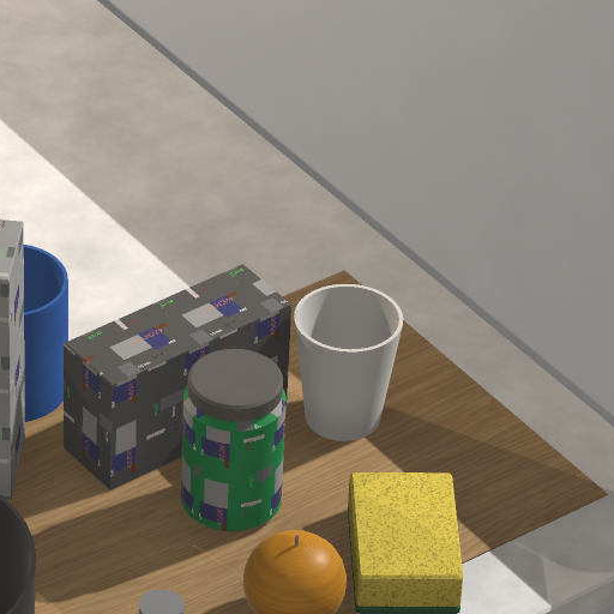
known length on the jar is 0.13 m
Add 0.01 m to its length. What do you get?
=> That comes to 0.14 m.
